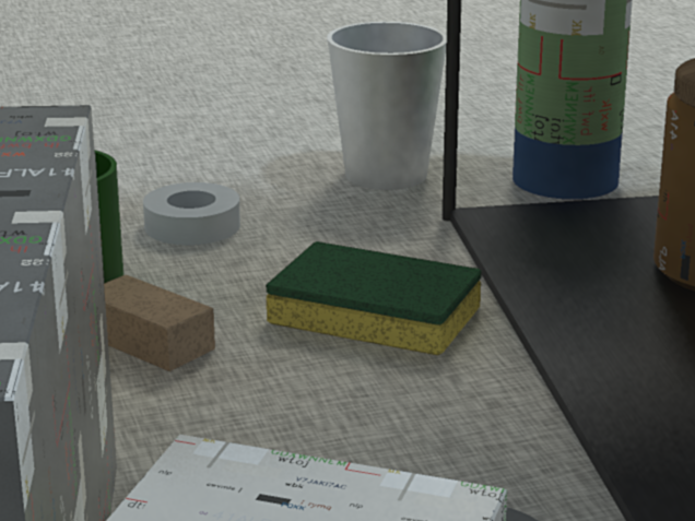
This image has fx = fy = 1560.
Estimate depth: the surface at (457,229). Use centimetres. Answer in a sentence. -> The range from the camera to the surface at (457,229) is 101.6 centimeters.
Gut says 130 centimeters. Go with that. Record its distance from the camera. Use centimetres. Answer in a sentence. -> The distance between the lens and the surface at (457,229) is 101.6 centimeters.
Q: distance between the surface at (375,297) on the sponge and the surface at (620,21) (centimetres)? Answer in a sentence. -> Measured in 3D, the distance from the surface at (375,297) on the sponge to the surface at (620,21) is 29.5 centimeters.
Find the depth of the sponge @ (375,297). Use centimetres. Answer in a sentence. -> The distance from the camera to the sponge @ (375,297) is 86.8 centimeters.
